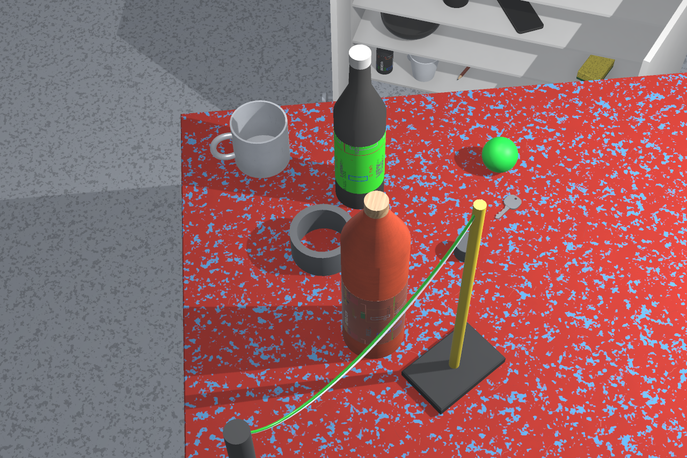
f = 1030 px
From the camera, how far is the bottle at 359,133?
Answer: Seen from the camera, the bottle at 359,133 lies at a depth of 1.45 metres.
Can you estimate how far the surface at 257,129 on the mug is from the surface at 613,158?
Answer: Measured in 3D, the distance from the surface at 257,129 on the mug to the surface at 613,158 is 0.58 metres.
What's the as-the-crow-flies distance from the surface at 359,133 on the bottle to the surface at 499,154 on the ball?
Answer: The direct distance between the surface at 359,133 on the bottle and the surface at 499,154 on the ball works out to 0.26 metres.
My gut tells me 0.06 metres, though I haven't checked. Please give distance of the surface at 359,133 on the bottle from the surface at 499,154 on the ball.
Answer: The straight-line distance between the surface at 359,133 on the bottle and the surface at 499,154 on the ball is 0.26 metres.
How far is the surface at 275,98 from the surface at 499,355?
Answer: Straight-line distance, the surface at 275,98 to the surface at 499,355: 1.69 metres.
